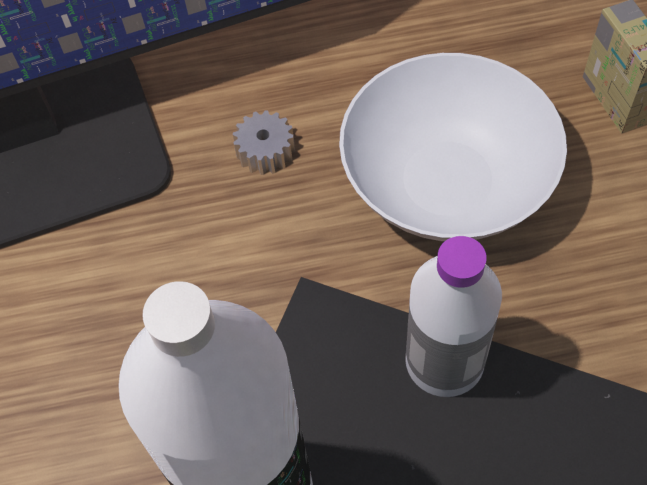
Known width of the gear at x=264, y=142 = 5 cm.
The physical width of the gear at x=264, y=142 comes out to 5 cm.
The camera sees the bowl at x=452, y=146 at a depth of 82 cm.
